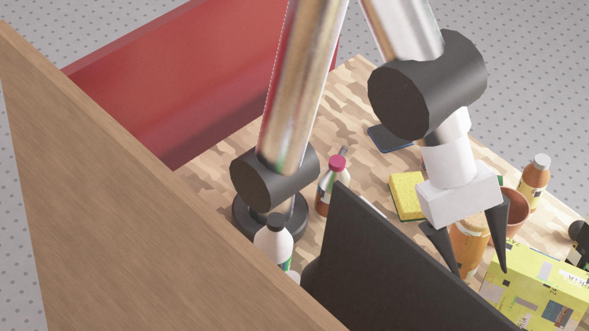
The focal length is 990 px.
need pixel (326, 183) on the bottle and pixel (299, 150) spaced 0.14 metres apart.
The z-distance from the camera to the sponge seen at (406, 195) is 1.83 metres.
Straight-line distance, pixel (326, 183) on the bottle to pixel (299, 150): 0.16 metres.
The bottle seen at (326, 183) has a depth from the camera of 1.74 metres.
